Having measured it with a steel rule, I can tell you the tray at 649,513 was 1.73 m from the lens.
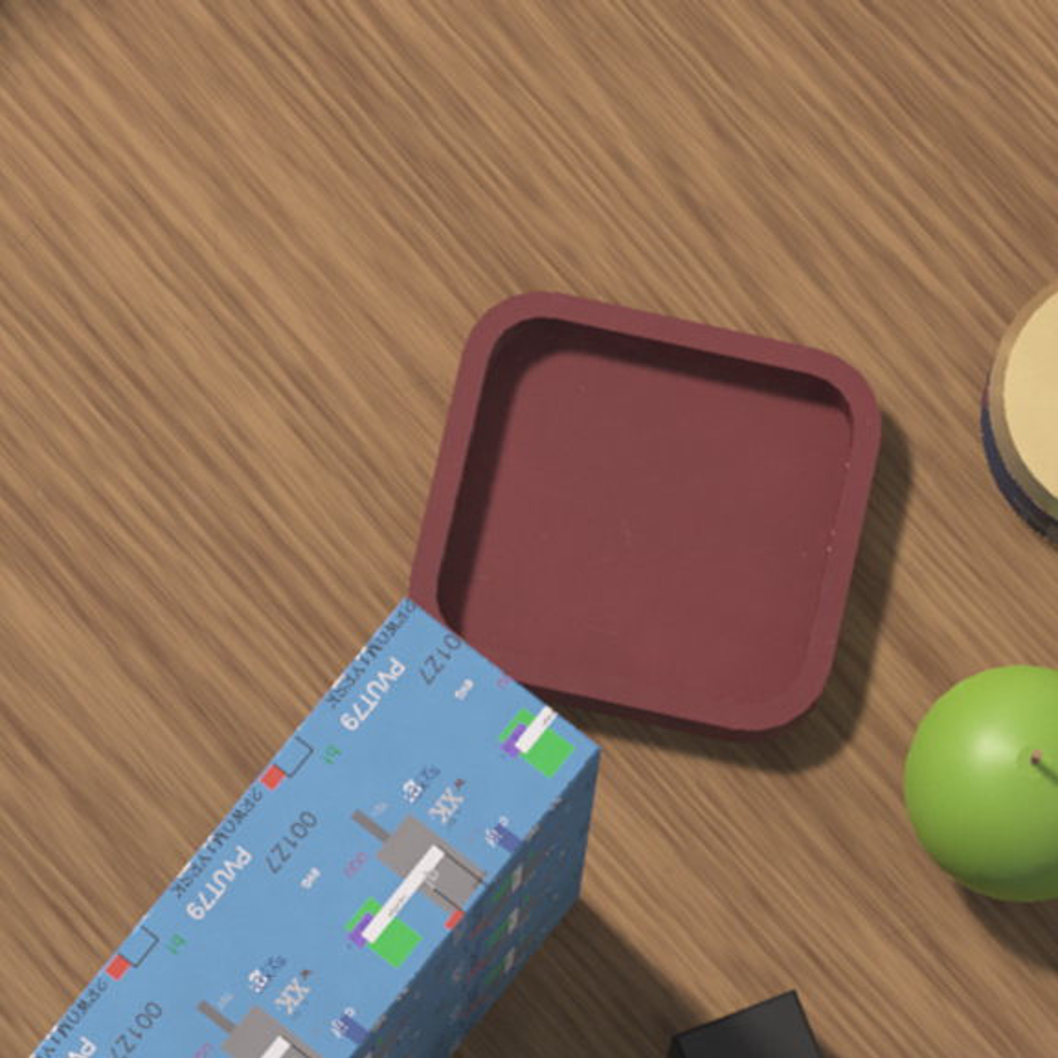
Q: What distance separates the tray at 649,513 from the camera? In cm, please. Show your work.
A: Depth = 173.0 cm (your figure)
Answer: 173.0 cm
